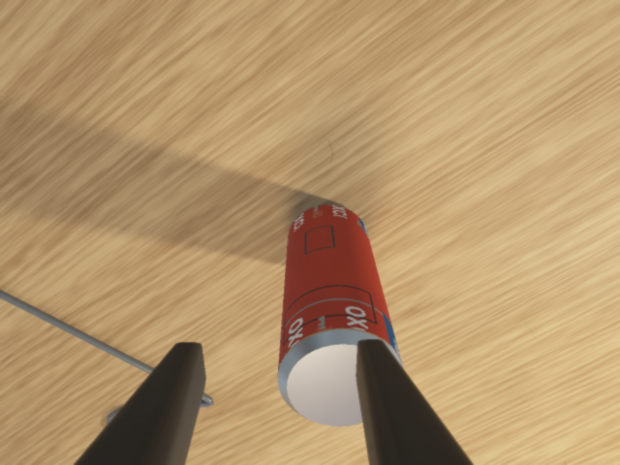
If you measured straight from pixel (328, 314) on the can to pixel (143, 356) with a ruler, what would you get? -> 21.8 cm
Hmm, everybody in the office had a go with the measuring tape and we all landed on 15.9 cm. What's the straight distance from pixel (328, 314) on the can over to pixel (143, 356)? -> 15.9 cm
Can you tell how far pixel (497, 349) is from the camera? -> 26.1 cm
